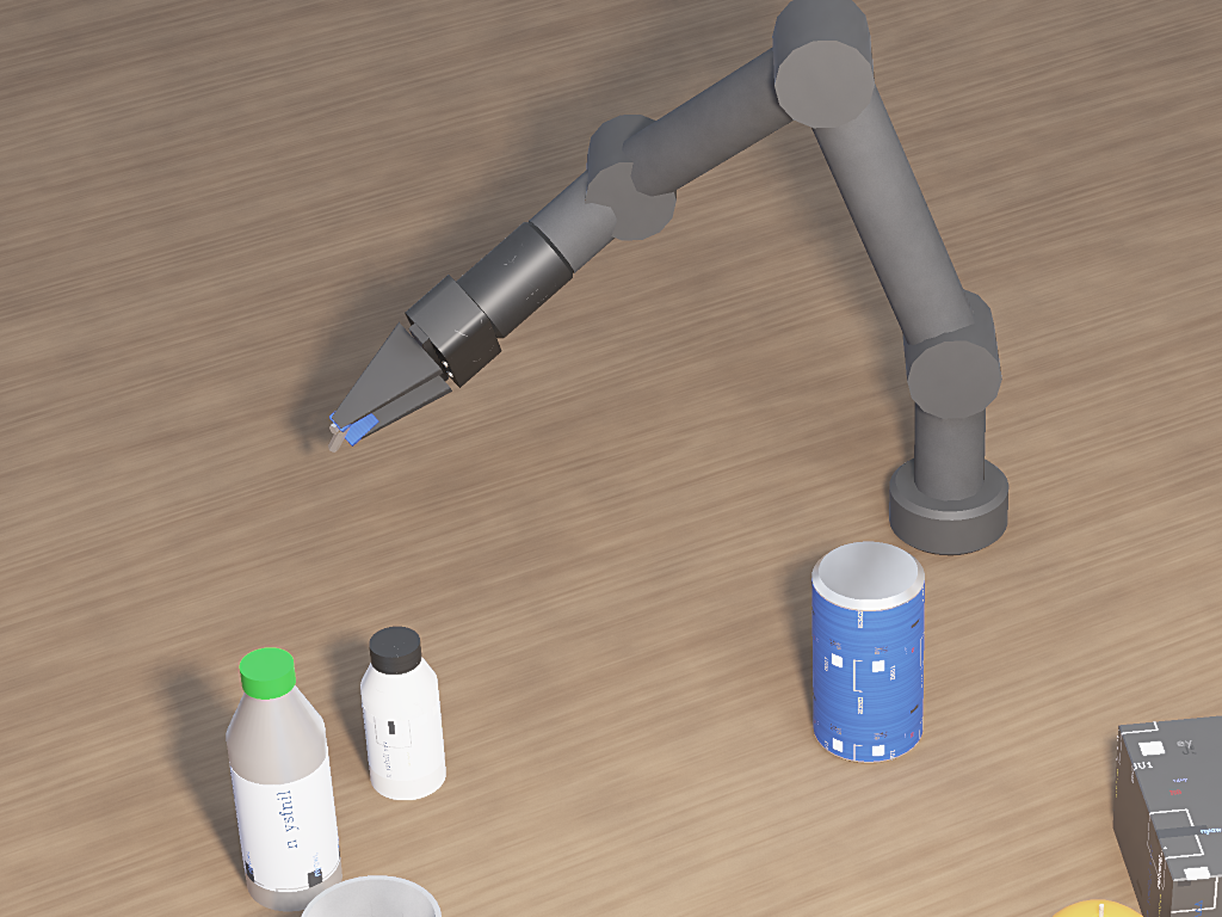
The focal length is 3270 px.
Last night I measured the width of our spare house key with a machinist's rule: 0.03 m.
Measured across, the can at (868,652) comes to 0.06 m.
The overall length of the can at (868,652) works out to 0.13 m.
